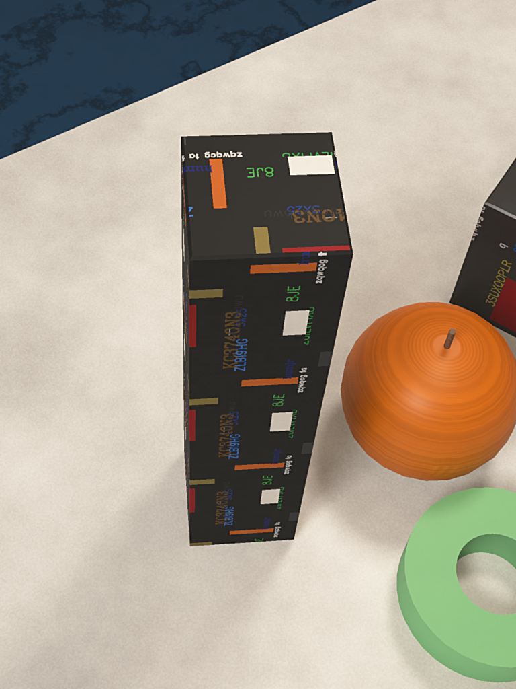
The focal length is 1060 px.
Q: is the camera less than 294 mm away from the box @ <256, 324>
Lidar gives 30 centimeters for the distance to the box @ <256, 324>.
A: no
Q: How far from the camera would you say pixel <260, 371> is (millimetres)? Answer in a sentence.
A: The camera is 322 mm from pixel <260, 371>.
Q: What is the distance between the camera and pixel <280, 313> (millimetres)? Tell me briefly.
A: Depth: 296 mm.
